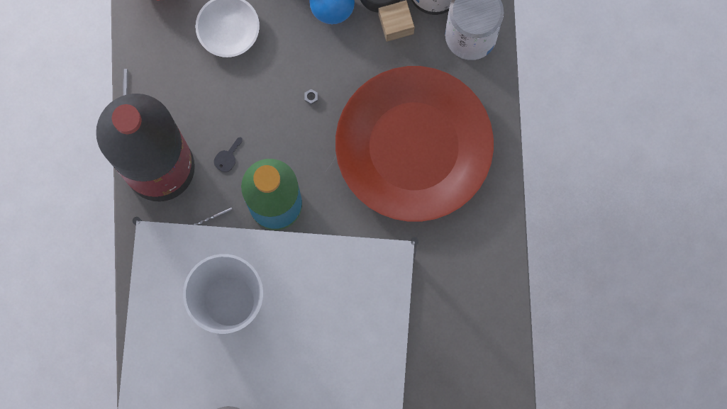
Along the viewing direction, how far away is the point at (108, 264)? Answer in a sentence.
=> Along the camera's viewing axis, the point at (108, 264) is 297 cm out.
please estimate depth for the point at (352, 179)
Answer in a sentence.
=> The camera sees the point at (352, 179) at a depth of 218 cm.
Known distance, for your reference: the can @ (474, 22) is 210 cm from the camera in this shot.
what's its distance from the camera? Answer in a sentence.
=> The can @ (474, 22) sits 210 cm from the camera.
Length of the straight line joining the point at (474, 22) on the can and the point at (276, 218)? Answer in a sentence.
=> Measured point to point, the point at (474, 22) on the can and the point at (276, 218) are 33 cm apart.
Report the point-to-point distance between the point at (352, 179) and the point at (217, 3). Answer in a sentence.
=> Measured point to point, the point at (352, 179) and the point at (217, 3) are 29 cm apart.
